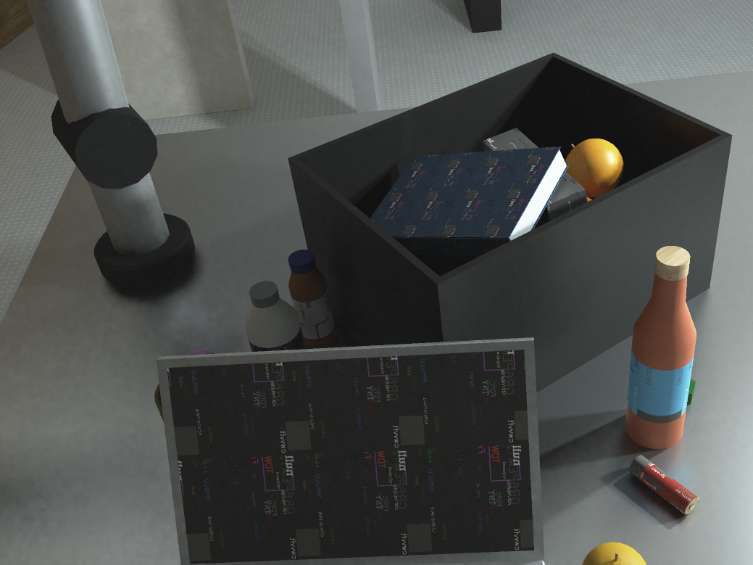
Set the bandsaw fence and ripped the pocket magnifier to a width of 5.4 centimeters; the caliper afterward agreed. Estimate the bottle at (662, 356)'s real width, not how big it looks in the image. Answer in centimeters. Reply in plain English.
The span of the bottle at (662, 356) from edge to edge is 5.7 centimeters.

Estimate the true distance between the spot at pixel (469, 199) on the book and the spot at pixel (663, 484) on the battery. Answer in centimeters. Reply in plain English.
Going straight from the spot at pixel (469, 199) on the book to the spot at pixel (663, 484) on the battery covers 35.7 centimeters.

